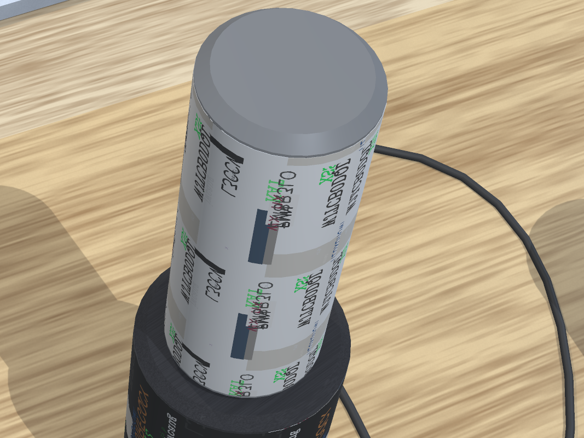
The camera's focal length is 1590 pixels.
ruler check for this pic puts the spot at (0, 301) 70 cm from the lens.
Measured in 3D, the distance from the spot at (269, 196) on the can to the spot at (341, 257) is 5 cm.
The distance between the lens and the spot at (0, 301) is 70 cm.
